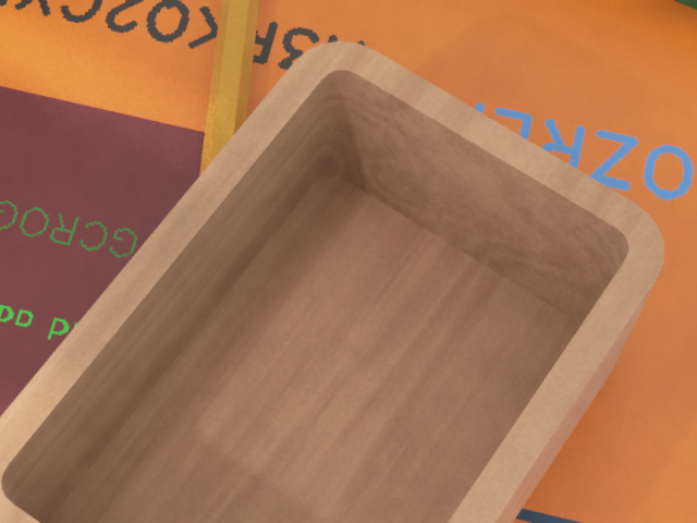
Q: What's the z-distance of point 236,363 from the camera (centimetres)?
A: 36
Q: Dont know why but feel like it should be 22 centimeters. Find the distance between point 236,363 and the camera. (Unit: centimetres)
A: 36
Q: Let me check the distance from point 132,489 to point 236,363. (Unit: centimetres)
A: 3.4
